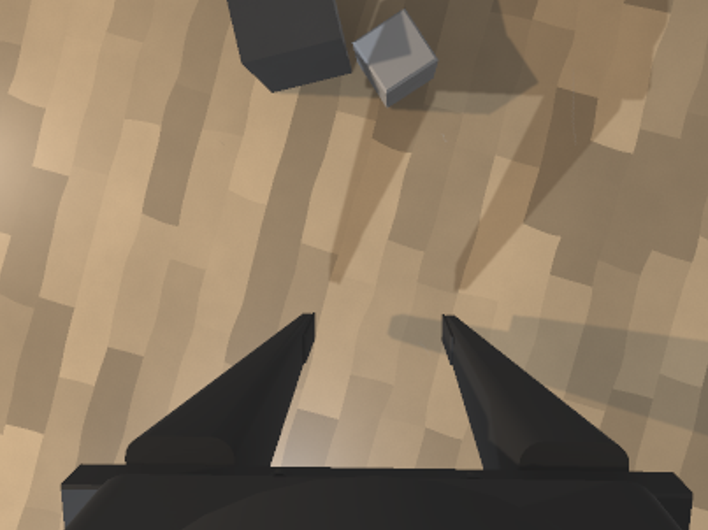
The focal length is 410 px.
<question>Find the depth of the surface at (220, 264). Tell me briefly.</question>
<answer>I'd say 19.6 cm.</answer>
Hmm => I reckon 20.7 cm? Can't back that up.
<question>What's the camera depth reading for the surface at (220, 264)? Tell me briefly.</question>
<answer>Estimated at 19.6 cm.</answer>
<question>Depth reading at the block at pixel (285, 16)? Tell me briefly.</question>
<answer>Depth: 14.1 cm.</answer>
